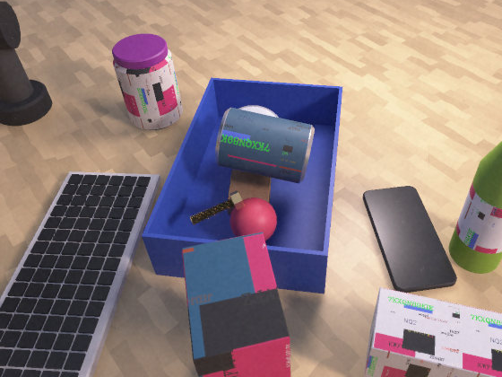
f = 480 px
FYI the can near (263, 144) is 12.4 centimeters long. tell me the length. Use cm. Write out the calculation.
Actual size ~ 12.4 cm (your figure)
Answer: 12.4 cm
